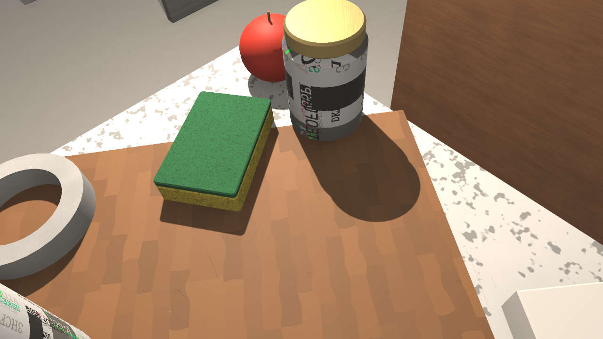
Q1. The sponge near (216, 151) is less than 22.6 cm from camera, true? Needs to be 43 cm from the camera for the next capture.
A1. no

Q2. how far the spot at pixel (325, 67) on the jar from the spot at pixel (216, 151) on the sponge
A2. Estimated: 12 cm.

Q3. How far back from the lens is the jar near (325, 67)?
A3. 32 cm.

